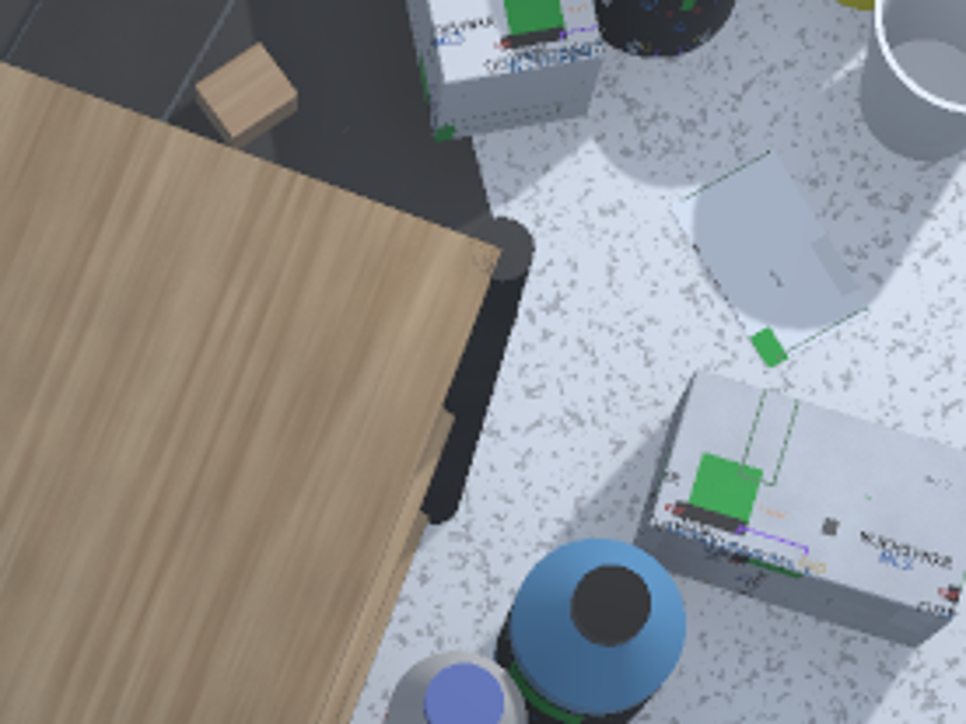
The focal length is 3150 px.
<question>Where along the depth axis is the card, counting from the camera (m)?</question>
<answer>It's 1.39 m away.</answer>
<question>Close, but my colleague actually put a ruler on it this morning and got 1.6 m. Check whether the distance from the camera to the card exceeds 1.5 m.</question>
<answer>yes</answer>
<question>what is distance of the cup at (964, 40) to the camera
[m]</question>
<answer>The camera is 1.61 m from the cup at (964, 40).</answer>
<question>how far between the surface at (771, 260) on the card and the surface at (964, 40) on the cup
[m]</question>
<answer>I get 0.15 m.</answer>
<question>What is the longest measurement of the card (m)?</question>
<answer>It's 0.1 m long.</answer>
